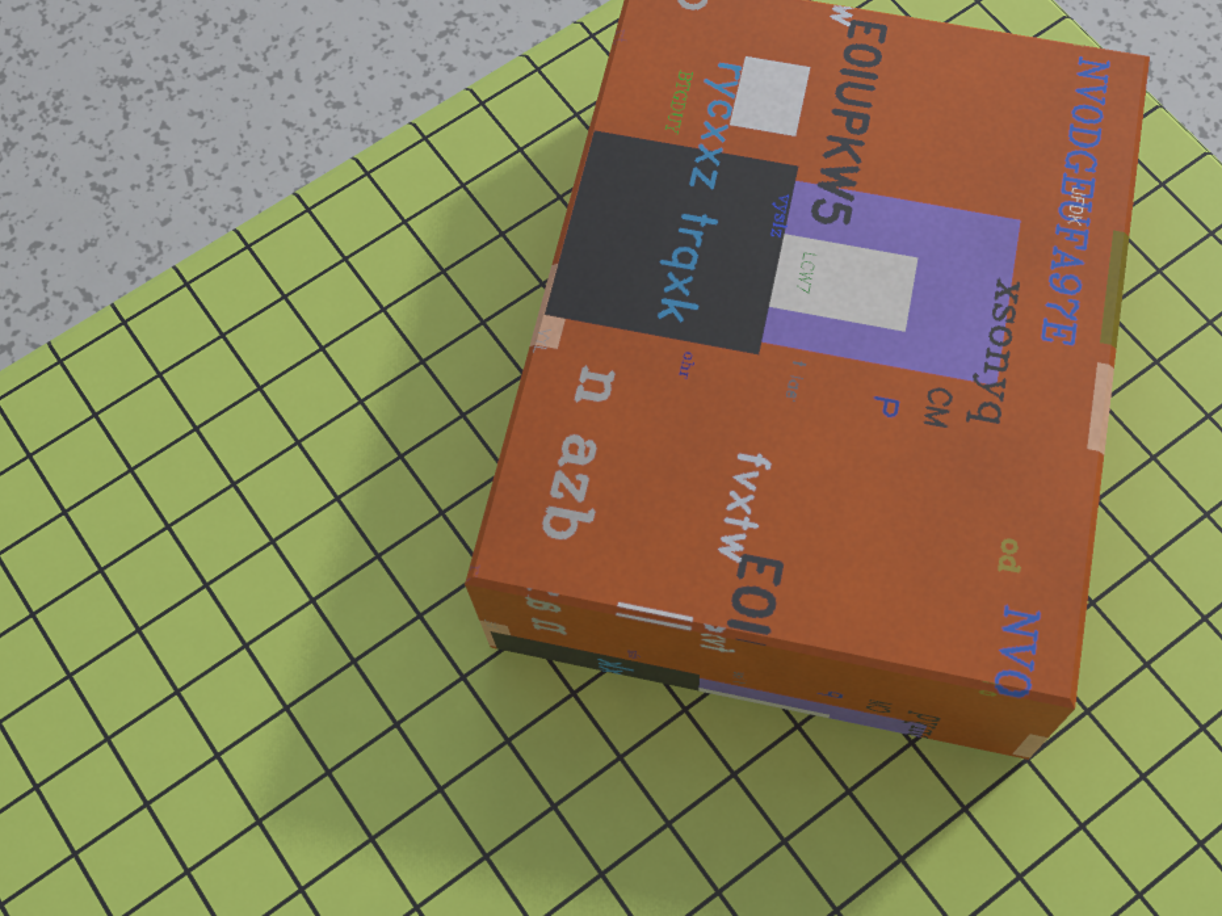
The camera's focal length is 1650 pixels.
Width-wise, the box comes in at 0.066 m.
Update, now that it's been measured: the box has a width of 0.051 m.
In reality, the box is 0.051 m wide.
